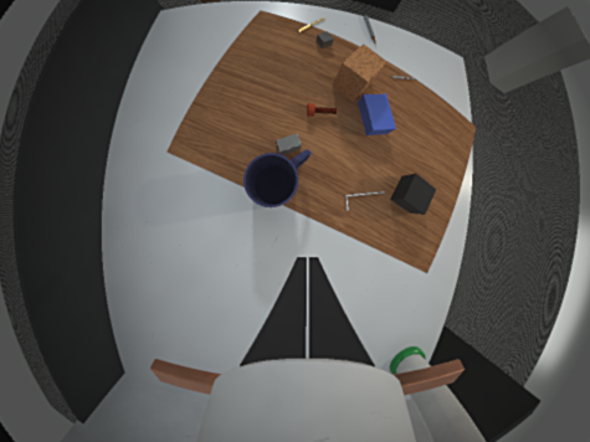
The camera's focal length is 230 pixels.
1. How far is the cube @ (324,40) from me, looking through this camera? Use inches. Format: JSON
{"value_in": 13}
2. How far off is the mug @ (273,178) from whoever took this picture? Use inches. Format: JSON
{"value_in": 14.5}
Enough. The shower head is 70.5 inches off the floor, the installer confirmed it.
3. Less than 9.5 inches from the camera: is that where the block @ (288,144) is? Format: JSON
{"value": false}
